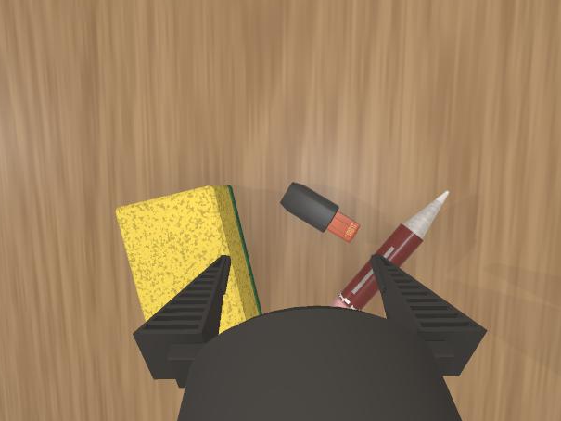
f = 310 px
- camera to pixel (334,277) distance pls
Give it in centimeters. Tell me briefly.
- Estimated at 18.5 cm.
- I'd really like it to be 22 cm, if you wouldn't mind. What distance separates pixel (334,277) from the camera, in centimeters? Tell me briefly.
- 18.5 cm.
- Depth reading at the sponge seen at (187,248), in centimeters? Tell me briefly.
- 16.2 cm from the camera.
